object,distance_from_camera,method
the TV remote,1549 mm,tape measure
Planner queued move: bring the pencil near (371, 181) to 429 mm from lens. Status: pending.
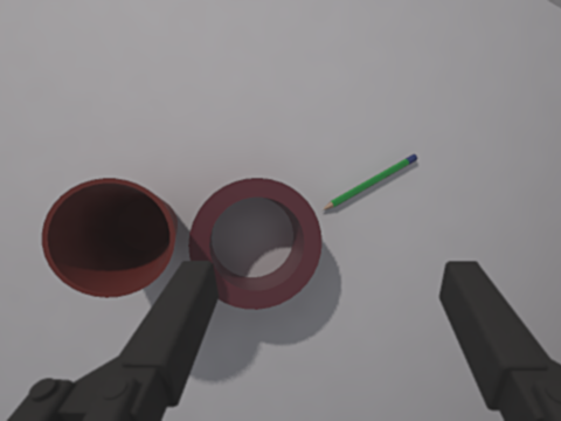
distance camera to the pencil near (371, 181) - 339 mm
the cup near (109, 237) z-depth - 290 mm
